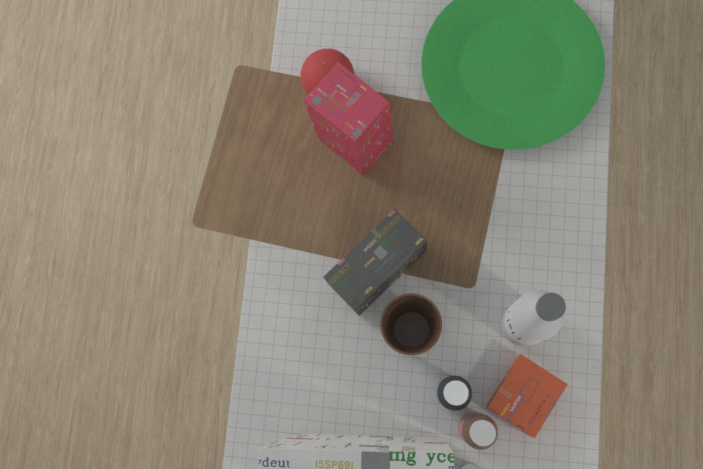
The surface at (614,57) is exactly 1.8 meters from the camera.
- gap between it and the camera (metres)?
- 1.8 meters
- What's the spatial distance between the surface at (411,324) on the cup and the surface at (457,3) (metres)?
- 0.484 meters
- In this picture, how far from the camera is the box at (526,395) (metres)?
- 1.054 meters
